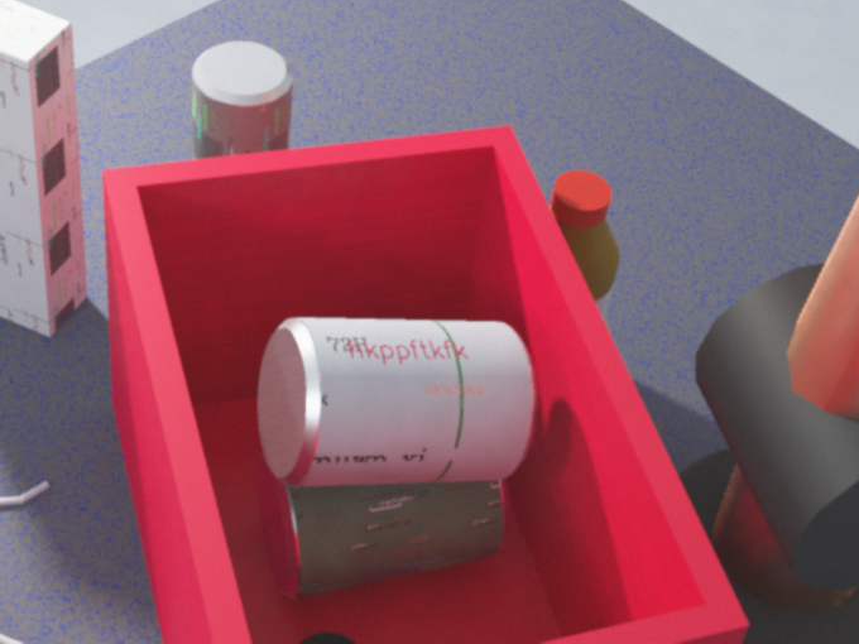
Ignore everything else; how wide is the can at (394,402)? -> 72 mm
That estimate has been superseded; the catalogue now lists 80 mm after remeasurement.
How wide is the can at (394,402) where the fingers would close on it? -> 80 mm
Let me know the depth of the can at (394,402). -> 795 mm
